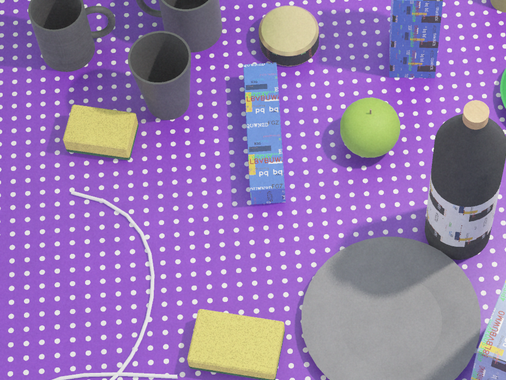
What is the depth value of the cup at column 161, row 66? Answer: The camera is 2.04 m from the cup at column 161, row 66.
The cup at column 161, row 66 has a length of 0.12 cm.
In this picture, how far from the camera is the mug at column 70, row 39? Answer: Approximately 2.02 m.
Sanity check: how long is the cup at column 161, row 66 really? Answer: It looks closer to 0.12 m, so I'd double-check that 0.12 cm.
